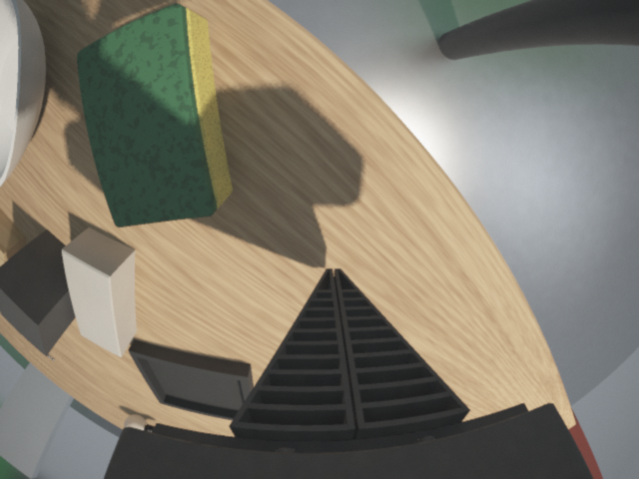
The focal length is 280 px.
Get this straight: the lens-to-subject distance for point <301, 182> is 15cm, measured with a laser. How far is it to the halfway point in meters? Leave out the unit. 0.075
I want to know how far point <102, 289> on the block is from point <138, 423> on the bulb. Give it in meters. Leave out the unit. 0.339
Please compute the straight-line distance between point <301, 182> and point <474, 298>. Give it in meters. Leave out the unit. 0.159
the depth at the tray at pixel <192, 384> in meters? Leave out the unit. 0.251
